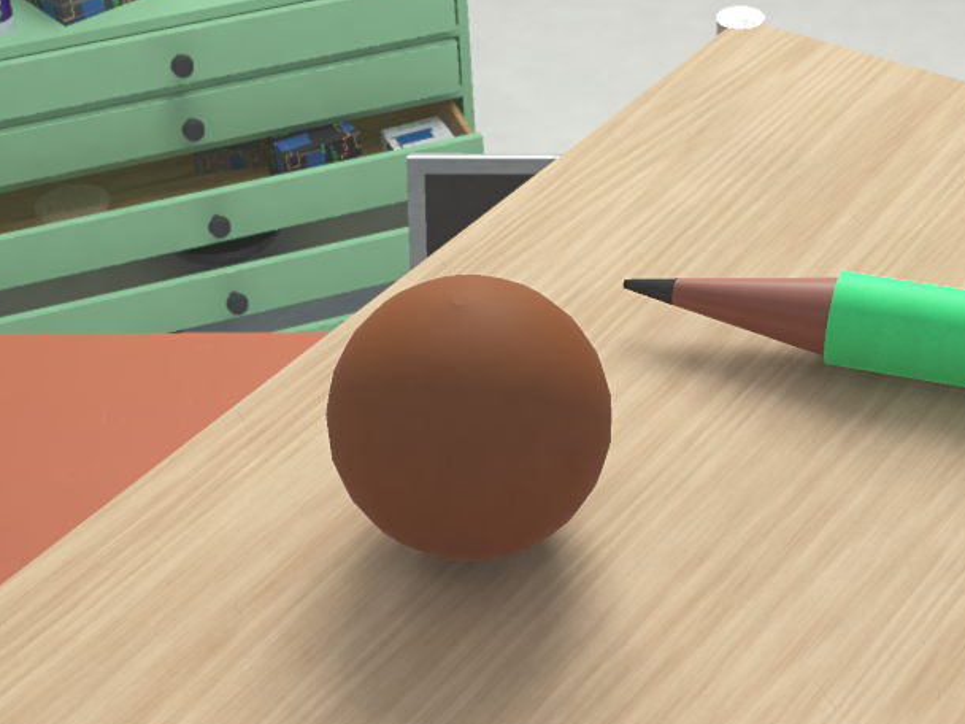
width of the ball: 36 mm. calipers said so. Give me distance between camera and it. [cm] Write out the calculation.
True span ≈ 3.6 cm (your figure)
Endpoints: (327, 418), (610, 418)
Span in pixels = 610 - 327 = 283 px
Focal length ≈ 1840 px
Depth = focal length · true span / span in pixels = 1840 · 3.6 / 283 = 23.4 cm
